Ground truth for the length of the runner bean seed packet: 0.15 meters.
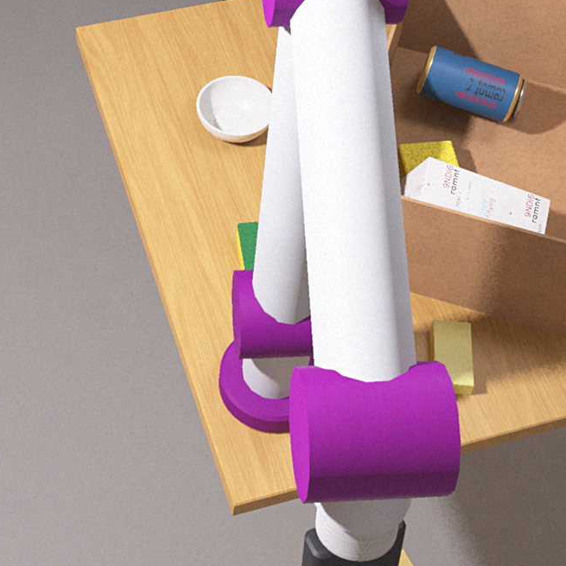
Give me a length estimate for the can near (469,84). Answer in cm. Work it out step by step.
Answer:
Depth: about 158.9 cm
Endpoints: (422, 68), (516, 99)
Apparent span = sqrt((516 - 422)^2 + (99 - 68)^2) = 99 px
Focal length: about 1250 px
Physical span = depth * apparent span / focal length = 158.9 * 99 / 1250 = 12.6 cm
